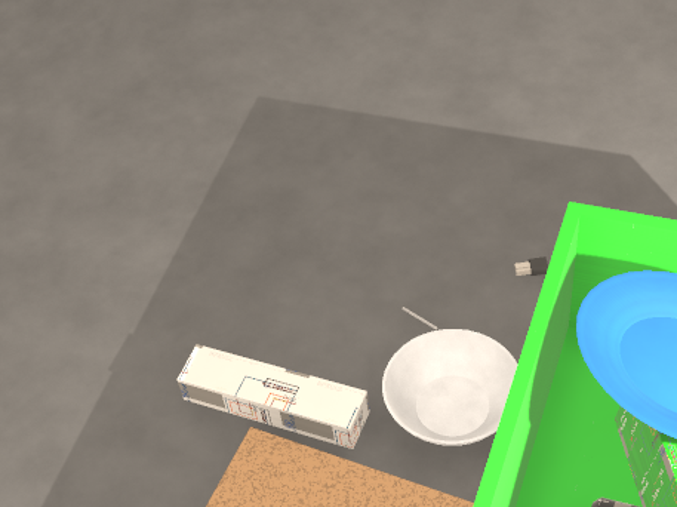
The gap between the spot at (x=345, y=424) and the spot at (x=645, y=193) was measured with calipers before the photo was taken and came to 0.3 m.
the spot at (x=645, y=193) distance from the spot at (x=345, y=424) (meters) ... 0.3
